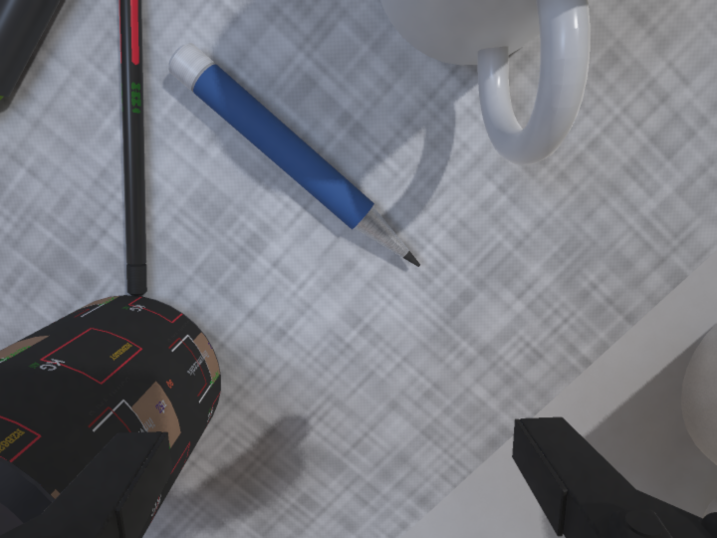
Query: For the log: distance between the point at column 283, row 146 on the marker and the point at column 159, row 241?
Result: Roughly 6.8 cm.
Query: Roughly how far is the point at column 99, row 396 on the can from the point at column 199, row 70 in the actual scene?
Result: Roughly 11.3 cm.
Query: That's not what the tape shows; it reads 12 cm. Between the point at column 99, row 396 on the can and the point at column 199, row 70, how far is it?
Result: 12 cm.
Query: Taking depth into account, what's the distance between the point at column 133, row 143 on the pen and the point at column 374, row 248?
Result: Roughly 10.7 cm.
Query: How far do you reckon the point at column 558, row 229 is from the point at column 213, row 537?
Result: Roughly 22.5 cm.
